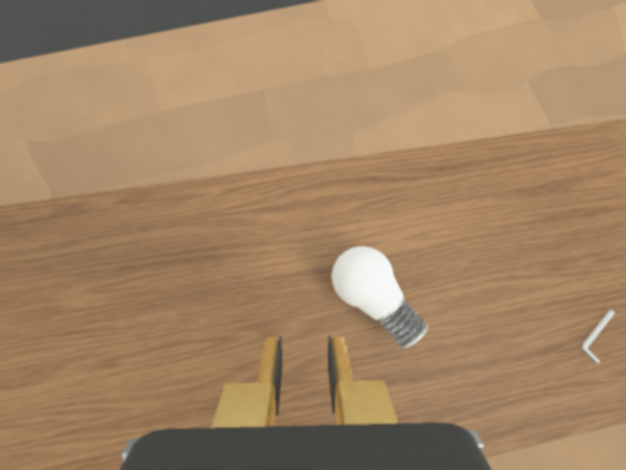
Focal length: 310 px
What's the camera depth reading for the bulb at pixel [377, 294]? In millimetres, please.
201 millimeters.
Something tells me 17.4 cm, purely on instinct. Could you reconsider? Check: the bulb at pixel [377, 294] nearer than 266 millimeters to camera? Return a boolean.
True
